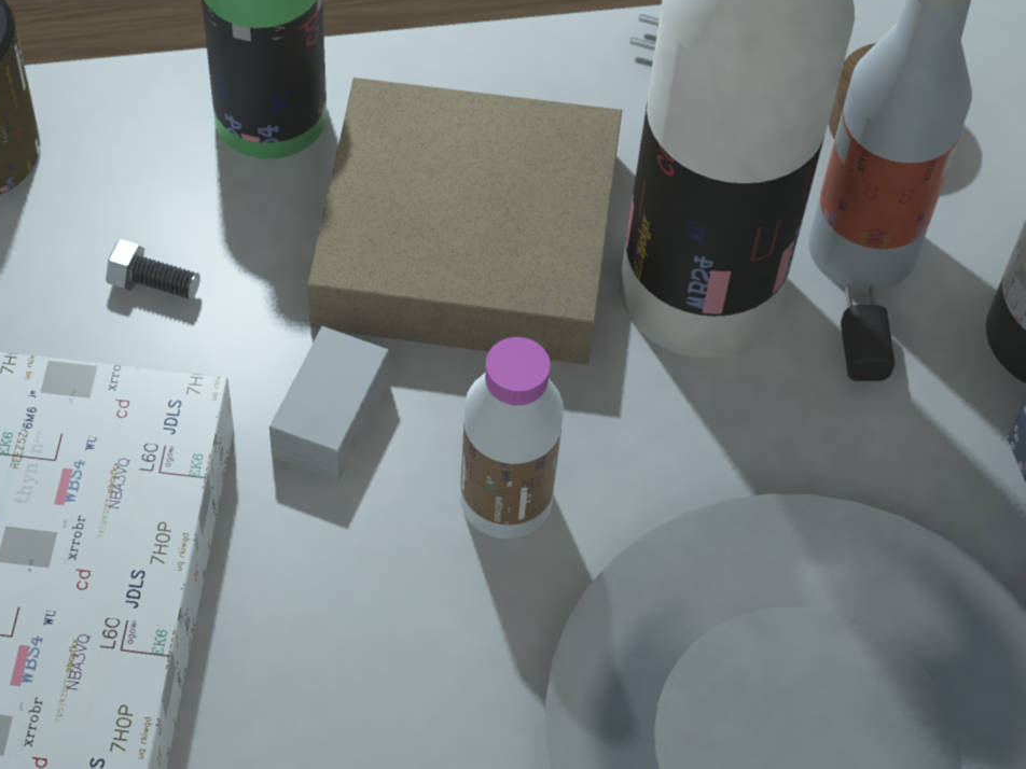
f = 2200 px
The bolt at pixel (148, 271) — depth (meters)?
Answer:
about 1.197 m
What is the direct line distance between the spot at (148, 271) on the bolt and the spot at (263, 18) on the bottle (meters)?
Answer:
about 0.152 m
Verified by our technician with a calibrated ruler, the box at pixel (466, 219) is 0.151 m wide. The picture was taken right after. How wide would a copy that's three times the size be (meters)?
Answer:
0.453 m
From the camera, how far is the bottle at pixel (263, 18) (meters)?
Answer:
about 1.162 m
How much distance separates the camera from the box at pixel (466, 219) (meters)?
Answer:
about 1.183 m
